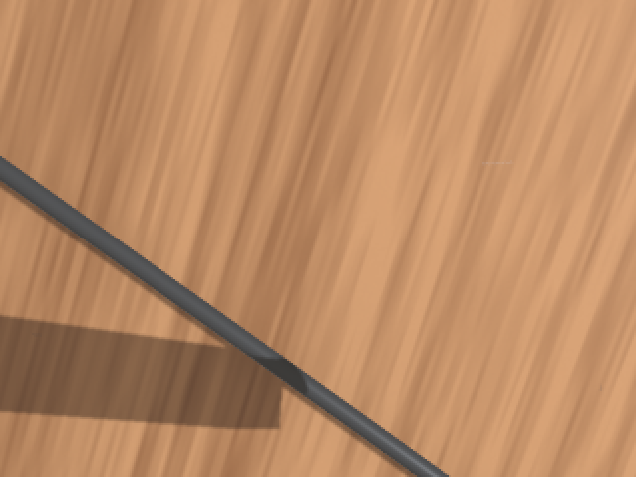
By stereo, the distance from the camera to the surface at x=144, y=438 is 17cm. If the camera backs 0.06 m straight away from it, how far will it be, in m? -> 0.23
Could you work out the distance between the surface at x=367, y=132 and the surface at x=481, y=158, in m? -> 0.022
